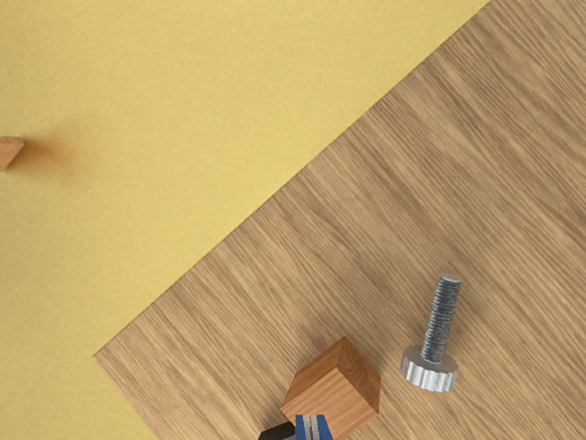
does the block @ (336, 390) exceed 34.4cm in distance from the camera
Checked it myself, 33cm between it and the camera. No.
